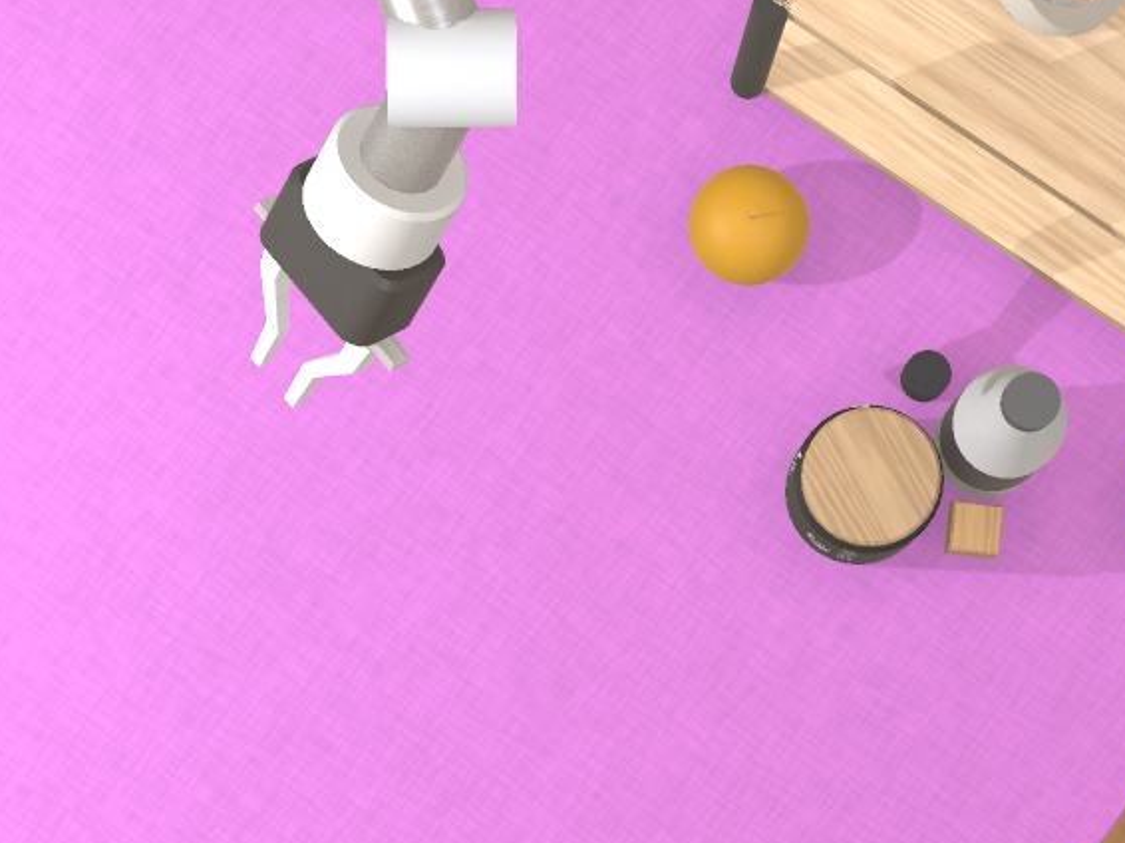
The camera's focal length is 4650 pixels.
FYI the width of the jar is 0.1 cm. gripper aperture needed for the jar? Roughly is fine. About 0.1 metres, going by the photo. Is 0.1 cm a typo?
